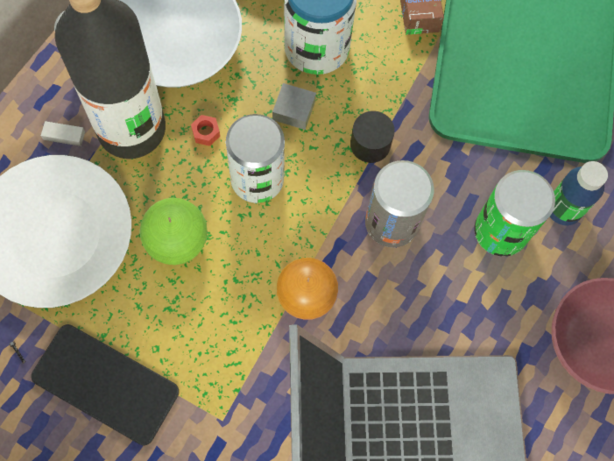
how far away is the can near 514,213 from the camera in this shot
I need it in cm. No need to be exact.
102

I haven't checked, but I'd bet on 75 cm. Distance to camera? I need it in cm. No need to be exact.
102

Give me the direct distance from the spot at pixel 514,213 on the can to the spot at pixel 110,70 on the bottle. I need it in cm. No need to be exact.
46

